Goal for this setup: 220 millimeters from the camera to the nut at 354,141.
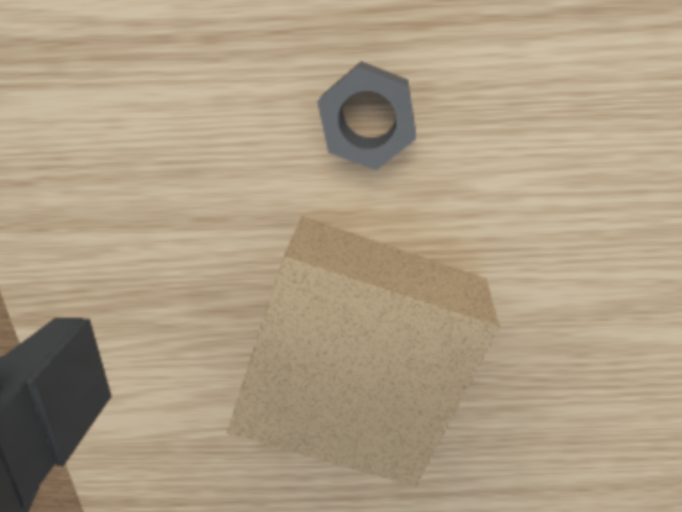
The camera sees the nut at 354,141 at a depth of 246 millimeters.
